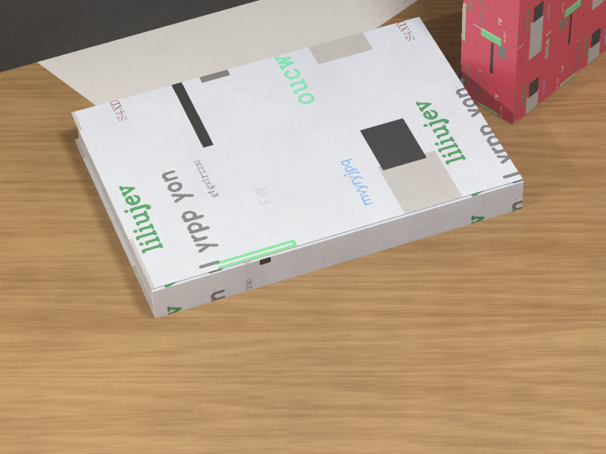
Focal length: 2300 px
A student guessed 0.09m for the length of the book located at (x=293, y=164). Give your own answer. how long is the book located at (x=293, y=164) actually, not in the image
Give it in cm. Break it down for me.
Depth ≈ 114.9 cm
Edges: (110, 216), (476, 107)
Size in pixels = sqrt((476 - 110)^2 + (216 - 107)^2) = 382 px
Real size = depth * size in pixels / focal length = 114.9 * 382 / 2300 = 19.1 cm
